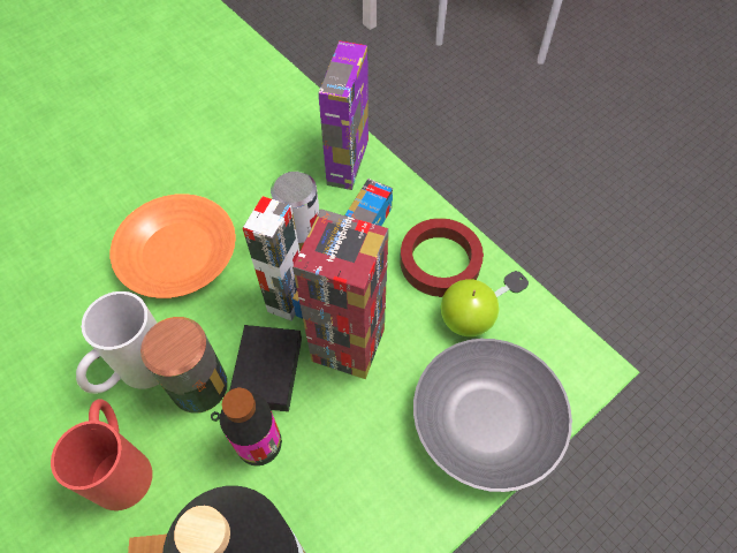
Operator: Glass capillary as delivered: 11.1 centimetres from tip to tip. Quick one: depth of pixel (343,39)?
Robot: 240.8 centimetres
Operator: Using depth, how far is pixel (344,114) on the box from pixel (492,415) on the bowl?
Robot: 39.5 centimetres
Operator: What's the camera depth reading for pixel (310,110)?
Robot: 97.9 centimetres
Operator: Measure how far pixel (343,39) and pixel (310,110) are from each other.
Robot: 156.4 centimetres
